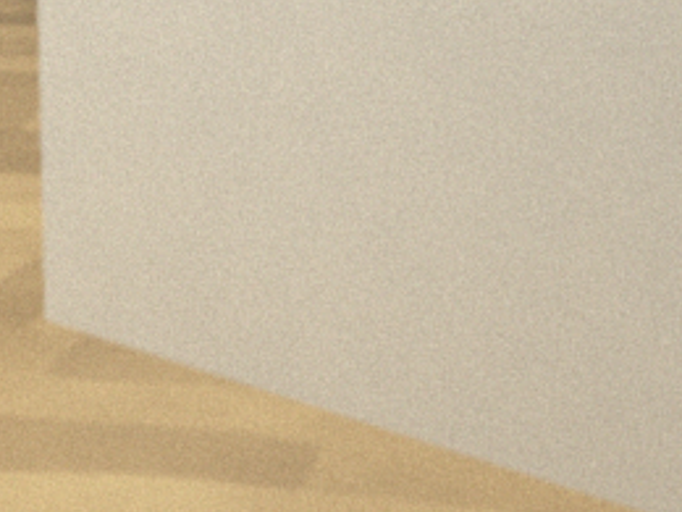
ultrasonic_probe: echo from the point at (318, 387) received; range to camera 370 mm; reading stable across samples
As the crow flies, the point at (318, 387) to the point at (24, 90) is 245 mm.
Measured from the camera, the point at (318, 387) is 370 mm away.
